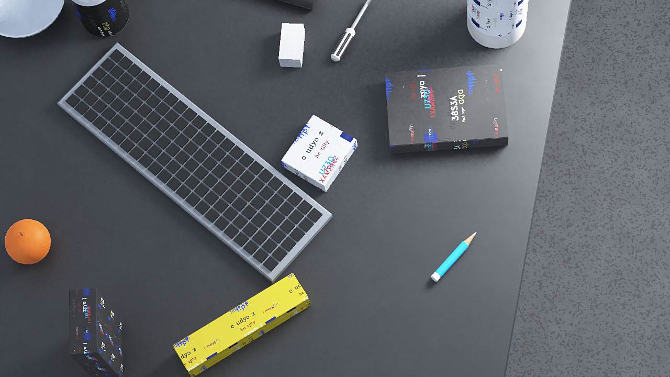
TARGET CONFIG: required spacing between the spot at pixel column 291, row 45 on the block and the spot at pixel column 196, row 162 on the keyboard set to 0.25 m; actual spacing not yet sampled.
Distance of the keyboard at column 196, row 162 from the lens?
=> 2.17 m, roughly.
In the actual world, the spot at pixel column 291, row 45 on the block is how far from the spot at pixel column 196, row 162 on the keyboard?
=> It comes to 0.23 m.
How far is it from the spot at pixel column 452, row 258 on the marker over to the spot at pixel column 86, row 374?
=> About 0.54 m apart.
